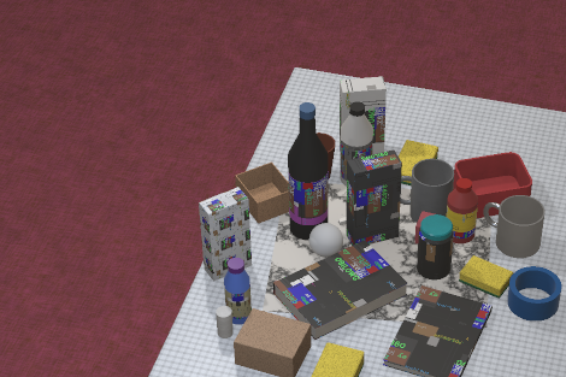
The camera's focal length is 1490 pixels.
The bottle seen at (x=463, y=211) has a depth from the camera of 2.86 m.
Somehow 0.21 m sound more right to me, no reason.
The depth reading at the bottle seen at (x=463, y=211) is 2.86 m.
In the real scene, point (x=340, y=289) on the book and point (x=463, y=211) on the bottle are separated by 0.29 m, point to point.
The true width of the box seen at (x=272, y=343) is 0.13 m.
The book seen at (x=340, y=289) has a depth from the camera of 2.79 m.
